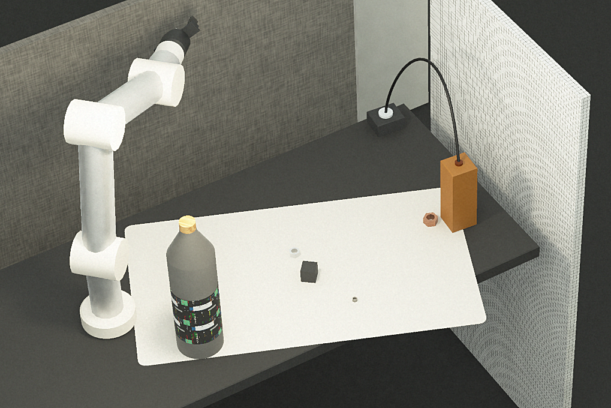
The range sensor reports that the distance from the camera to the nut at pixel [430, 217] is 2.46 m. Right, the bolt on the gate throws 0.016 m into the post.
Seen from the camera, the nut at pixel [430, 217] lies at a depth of 2.46 m.
